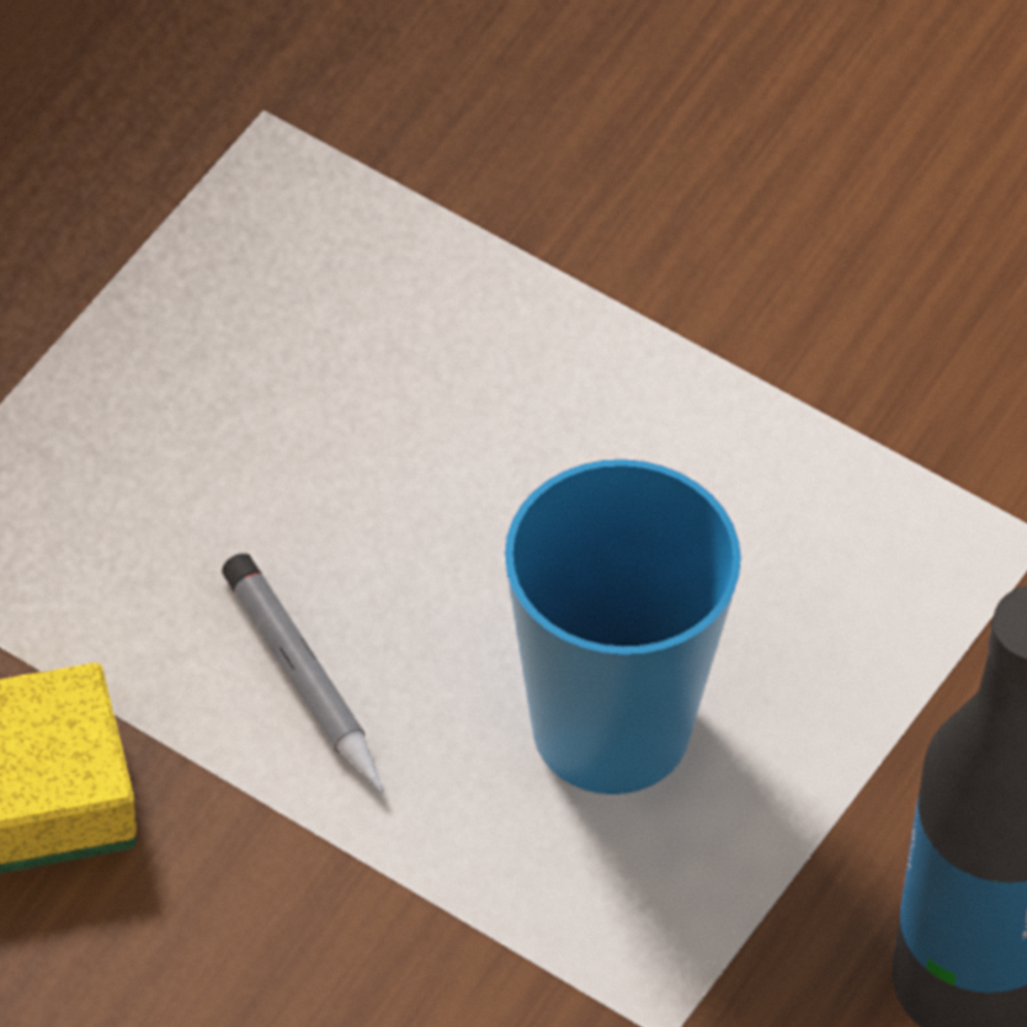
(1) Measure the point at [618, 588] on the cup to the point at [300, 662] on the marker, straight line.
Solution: 0.12m
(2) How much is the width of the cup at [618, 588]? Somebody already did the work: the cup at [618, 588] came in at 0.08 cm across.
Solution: I think there's been a mix-up: it looks like 0.08m, not 0.08 cm.
